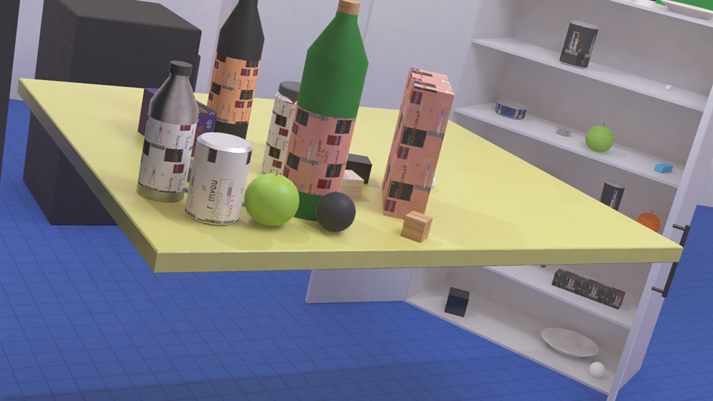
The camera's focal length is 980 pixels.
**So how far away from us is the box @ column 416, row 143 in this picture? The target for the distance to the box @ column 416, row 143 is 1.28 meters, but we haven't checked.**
about 1.46 meters

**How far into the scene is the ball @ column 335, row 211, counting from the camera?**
about 1.35 meters

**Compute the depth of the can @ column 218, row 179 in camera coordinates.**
about 1.27 meters

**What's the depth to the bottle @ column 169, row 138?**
about 1.31 meters

